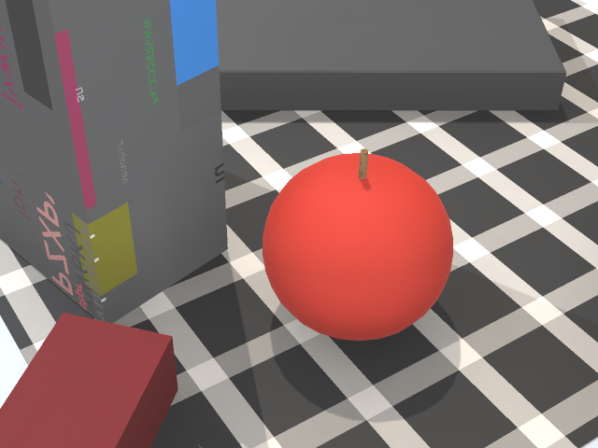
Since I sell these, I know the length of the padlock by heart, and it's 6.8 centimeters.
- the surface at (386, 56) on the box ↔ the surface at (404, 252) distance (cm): 16.5
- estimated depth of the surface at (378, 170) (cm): 29.5
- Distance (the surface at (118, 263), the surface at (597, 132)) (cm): 23
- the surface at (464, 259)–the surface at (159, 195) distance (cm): 12
